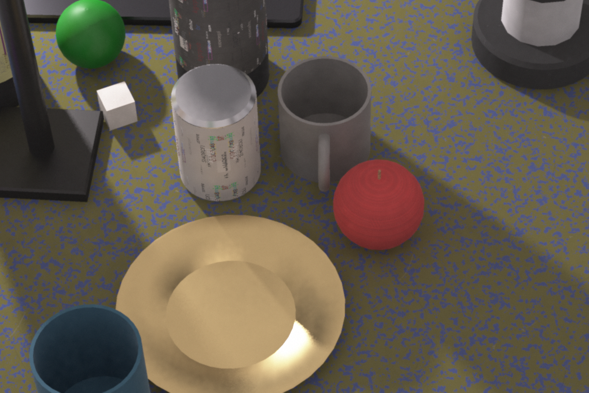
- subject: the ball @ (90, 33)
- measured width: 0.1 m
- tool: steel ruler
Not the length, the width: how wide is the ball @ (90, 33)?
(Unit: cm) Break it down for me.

Real size = 10.0 cm, as given
No estimate is needed, so the answer is 10.0 cm.
